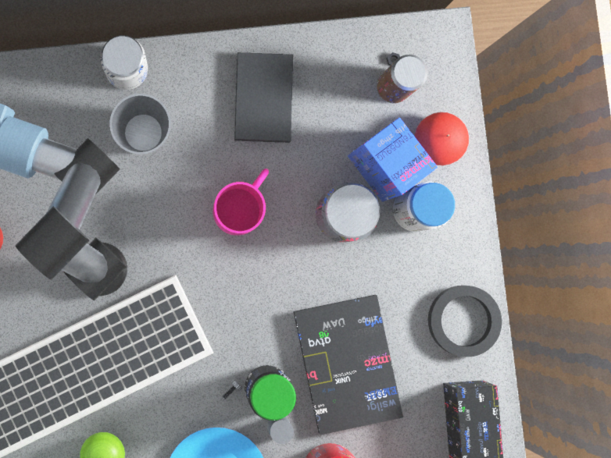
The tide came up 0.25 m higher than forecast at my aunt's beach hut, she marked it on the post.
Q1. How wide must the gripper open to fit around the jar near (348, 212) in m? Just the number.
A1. 0.09

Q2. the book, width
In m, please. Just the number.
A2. 0.13

